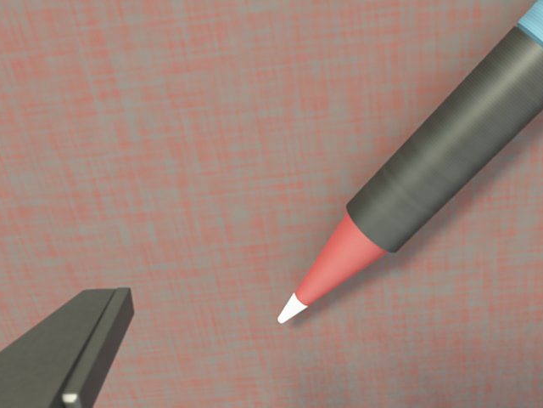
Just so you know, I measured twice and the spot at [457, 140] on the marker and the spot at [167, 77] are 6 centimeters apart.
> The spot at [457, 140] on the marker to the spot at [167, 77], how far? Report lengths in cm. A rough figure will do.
6 centimeters.
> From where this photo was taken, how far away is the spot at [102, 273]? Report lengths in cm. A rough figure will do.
About 15 centimeters.
